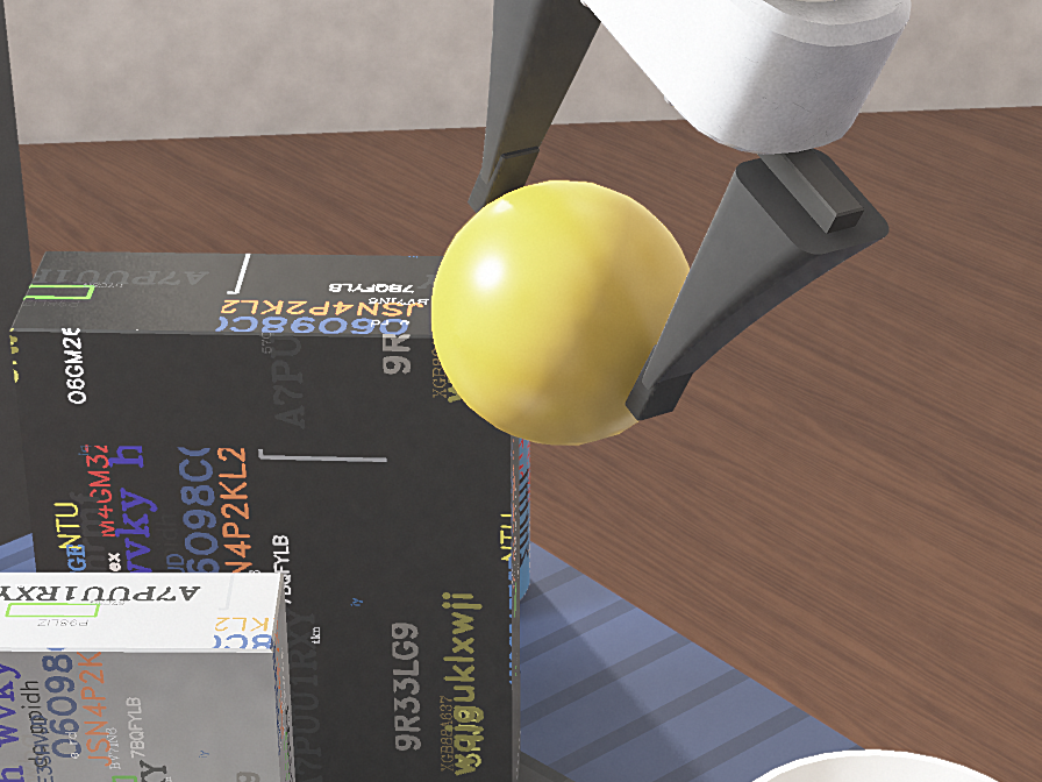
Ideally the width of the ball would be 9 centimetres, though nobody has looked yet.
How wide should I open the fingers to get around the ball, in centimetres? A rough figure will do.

Approximately 6 centimetres.

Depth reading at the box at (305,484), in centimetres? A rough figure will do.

That's 87 centimetres.

